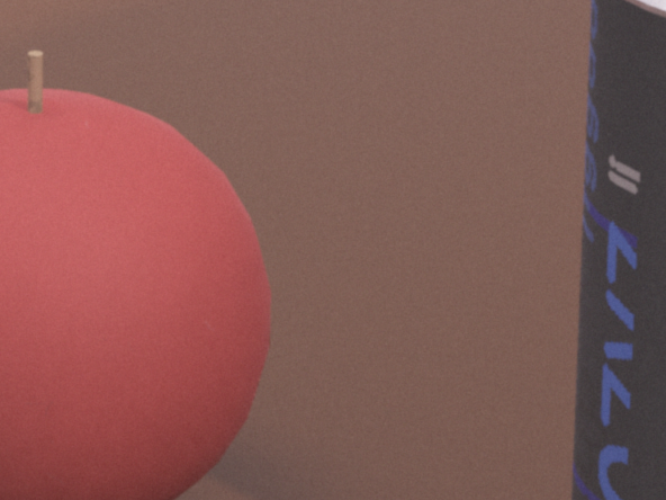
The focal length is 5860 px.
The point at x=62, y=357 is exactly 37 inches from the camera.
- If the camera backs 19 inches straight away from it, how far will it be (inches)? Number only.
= 56
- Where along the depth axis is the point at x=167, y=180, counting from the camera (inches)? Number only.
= 37.6
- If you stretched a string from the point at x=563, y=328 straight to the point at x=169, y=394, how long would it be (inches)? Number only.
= 5.5
